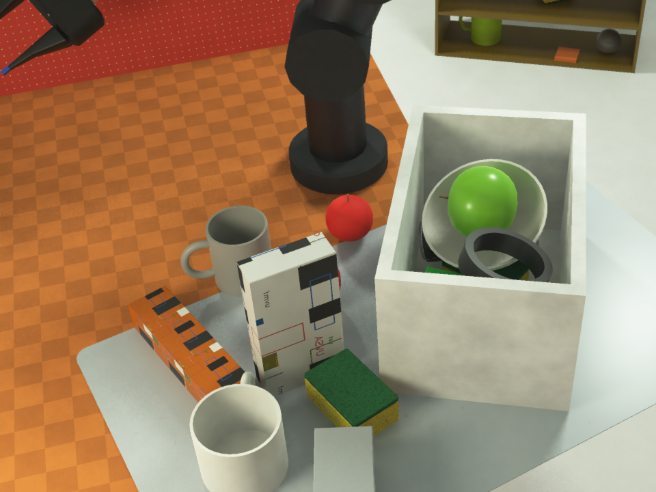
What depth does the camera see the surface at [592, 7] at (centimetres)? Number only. 273.5
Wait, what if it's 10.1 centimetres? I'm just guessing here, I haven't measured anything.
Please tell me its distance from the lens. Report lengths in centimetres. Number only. 273.5
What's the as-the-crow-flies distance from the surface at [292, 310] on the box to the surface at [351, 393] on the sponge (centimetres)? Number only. 10.8
